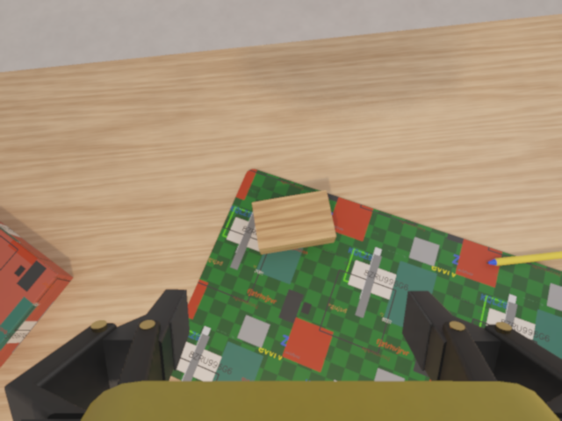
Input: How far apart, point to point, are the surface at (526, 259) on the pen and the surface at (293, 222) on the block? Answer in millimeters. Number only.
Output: 261
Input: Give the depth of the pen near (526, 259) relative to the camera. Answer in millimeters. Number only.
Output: 404
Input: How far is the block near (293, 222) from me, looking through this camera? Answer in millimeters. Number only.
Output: 408
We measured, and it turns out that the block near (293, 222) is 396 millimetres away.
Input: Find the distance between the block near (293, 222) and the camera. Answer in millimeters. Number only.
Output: 396
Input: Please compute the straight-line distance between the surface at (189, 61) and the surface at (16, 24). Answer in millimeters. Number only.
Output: 1746
